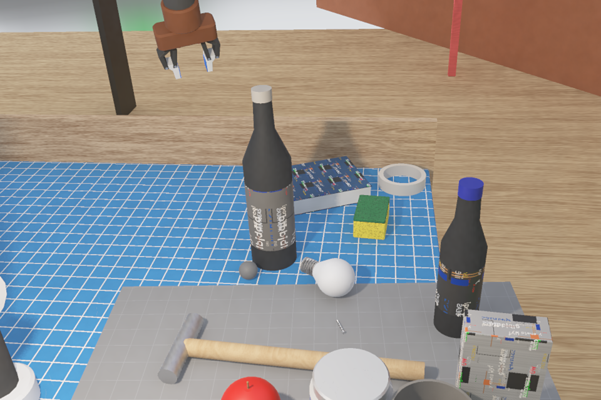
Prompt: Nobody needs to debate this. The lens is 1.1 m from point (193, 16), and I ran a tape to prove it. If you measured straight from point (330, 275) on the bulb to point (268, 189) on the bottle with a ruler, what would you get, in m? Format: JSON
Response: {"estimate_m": 0.185}

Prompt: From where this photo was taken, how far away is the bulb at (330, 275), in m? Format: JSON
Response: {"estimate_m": 1.03}

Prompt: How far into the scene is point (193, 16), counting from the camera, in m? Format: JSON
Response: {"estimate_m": 1.1}

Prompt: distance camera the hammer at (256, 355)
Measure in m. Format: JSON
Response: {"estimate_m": 0.919}

